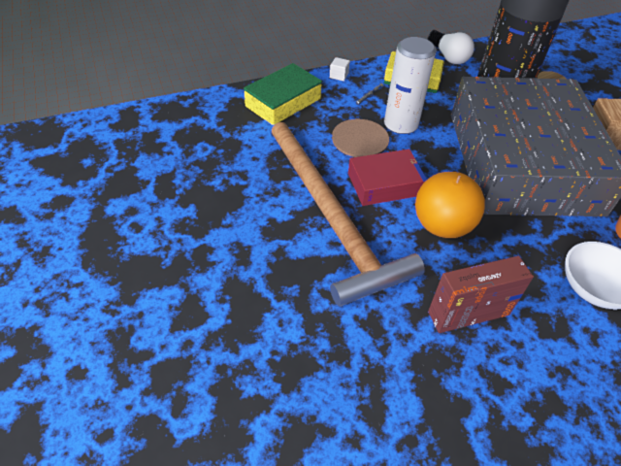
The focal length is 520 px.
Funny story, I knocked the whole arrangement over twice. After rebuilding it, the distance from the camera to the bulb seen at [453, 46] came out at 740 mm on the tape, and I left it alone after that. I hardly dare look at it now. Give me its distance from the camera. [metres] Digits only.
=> 0.74
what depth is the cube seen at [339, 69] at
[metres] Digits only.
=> 0.721
